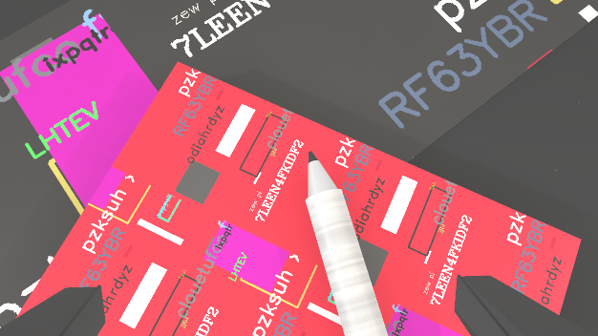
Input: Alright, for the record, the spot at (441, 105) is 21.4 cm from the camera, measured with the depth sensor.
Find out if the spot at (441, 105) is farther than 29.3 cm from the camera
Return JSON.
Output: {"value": false}
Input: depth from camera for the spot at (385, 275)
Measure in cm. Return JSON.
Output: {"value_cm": 17.3}
